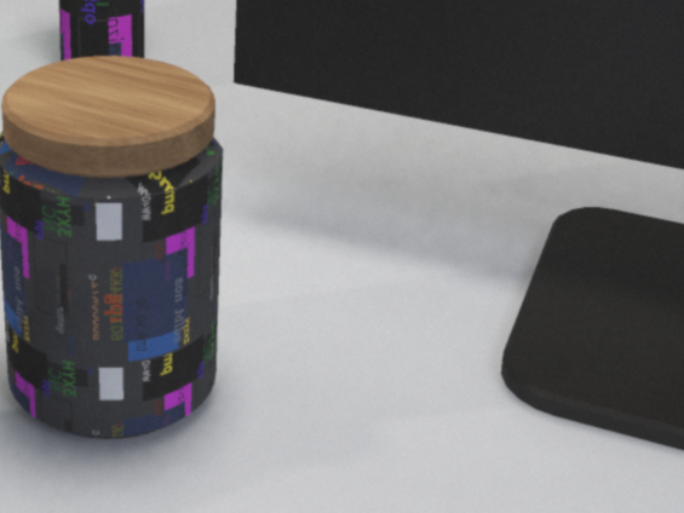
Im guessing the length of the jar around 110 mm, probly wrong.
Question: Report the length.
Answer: About 144 mm.

